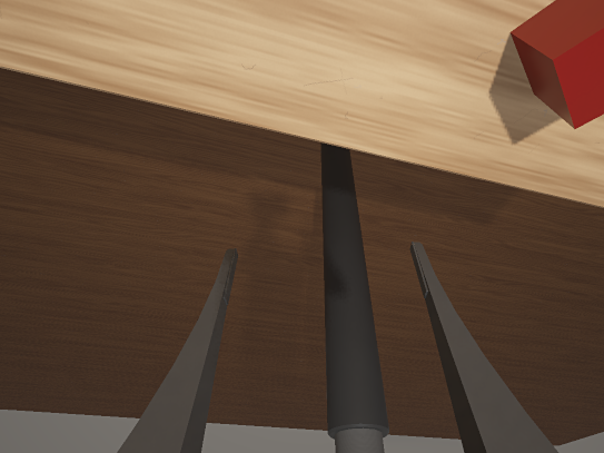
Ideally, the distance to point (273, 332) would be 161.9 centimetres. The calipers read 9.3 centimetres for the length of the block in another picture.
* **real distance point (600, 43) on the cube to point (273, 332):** 231 centimetres.
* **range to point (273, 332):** 225.3 centimetres.
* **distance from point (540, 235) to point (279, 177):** 127.6 centimetres.
